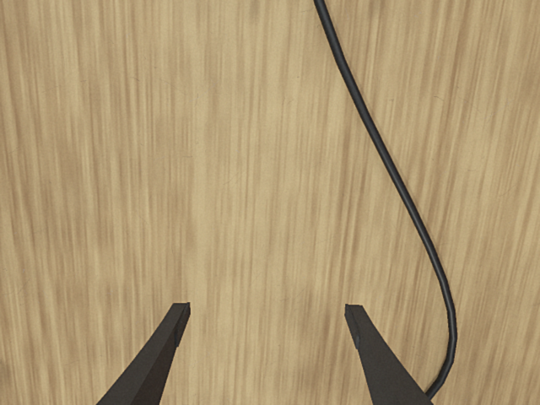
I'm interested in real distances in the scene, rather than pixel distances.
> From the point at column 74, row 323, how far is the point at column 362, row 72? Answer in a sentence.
Going straight from the point at column 74, row 323 to the point at column 362, row 72 covers 26.4 centimeters.
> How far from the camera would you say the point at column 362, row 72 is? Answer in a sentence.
Seen from the camera, the point at column 362, row 72 lies at a depth of 24.3 centimeters.
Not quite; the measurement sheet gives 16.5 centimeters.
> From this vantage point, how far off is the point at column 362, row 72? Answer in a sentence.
The point at column 362, row 72 is at a depth of 16.5 centimeters.
